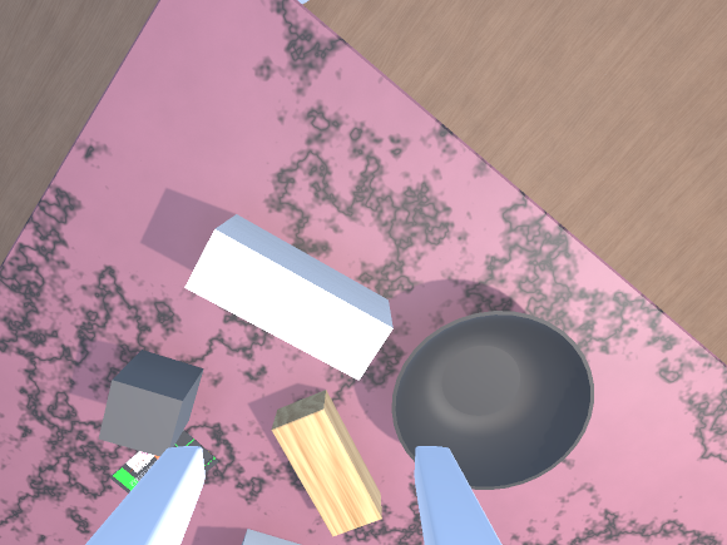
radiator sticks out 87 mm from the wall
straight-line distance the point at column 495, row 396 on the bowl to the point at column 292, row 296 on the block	200 mm
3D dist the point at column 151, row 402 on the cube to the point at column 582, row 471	369 mm
